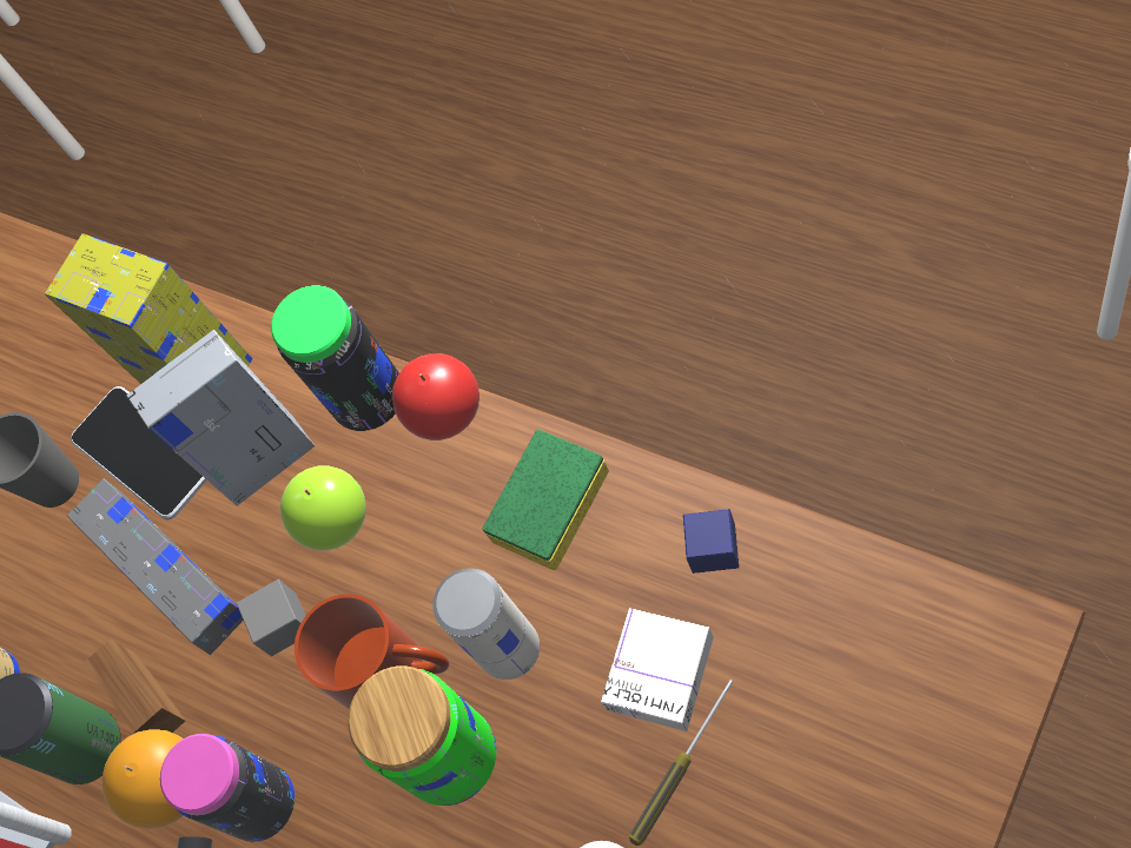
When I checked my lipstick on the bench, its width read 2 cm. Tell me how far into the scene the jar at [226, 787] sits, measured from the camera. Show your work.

Real span ≈ 6.1 cm
Edge pixels: (208, 825), (246, 749)
Apparent span = √((246 - 208)² + (825 - 749)²) = 85 px
Focal length ≈ 1540 px
Depth = focal length · real span / apparent span = 1540 · 6.1 / 85 = 110.5 cm
